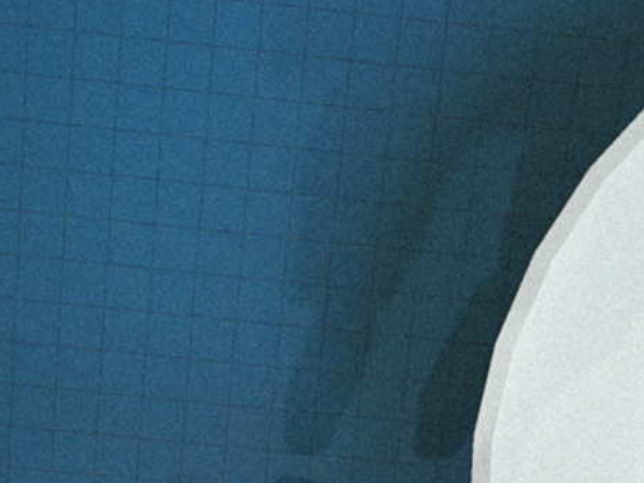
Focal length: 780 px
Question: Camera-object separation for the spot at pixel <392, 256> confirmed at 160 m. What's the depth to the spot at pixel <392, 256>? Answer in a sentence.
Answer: About 164 millimeters, going by the photo. Is 160 m a typo?

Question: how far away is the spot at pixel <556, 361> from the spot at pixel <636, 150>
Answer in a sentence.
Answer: My estimate is 43 millimeters.

